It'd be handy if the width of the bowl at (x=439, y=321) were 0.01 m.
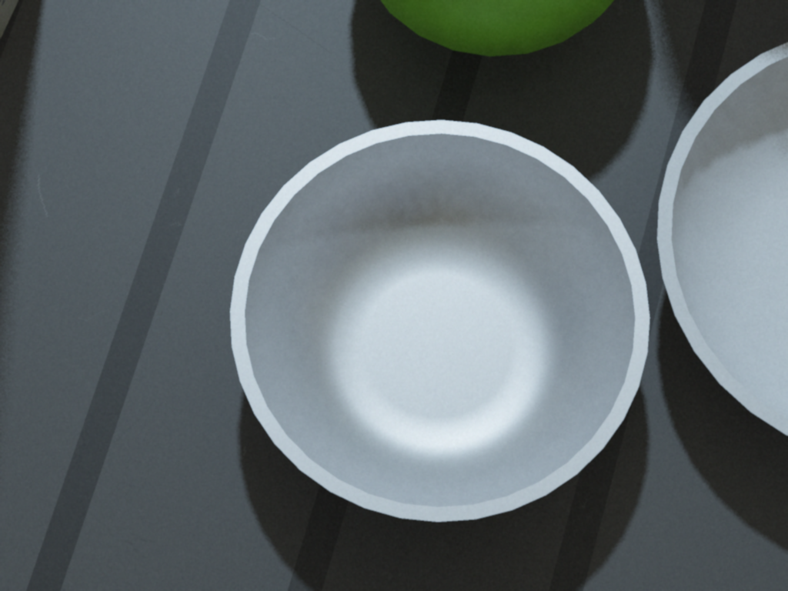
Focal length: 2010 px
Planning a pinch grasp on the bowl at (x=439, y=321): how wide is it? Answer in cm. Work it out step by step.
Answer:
Depth ≈ 41.9 cm
Endpoints: (231, 334), (648, 307)
Size in pixels = sqrt((648 - 231)^2 + (334 - 307)^2) = 418 px
Physical size = depth * size in pixels / focal length = 41.9 * 418 / 2010 = 8.7 cm
